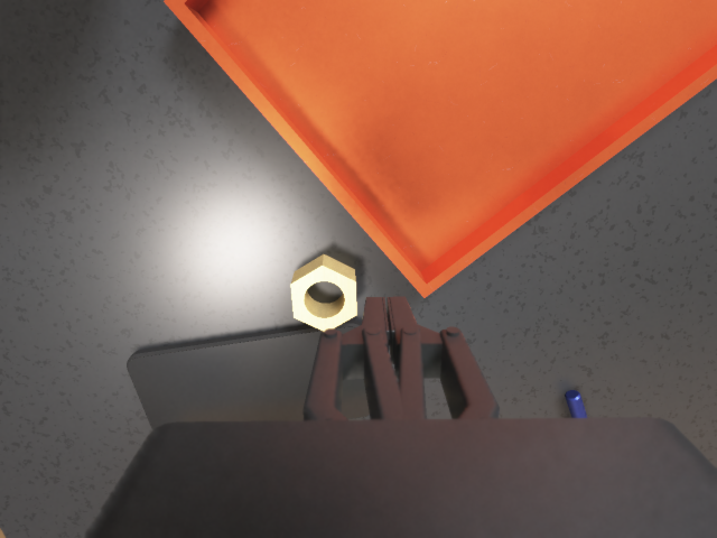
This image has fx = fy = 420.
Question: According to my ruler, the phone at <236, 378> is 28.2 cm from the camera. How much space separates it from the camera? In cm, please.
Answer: 28.2 cm

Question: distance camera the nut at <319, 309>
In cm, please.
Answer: approximately 26.3 cm

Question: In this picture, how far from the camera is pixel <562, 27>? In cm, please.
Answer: approximately 21.7 cm

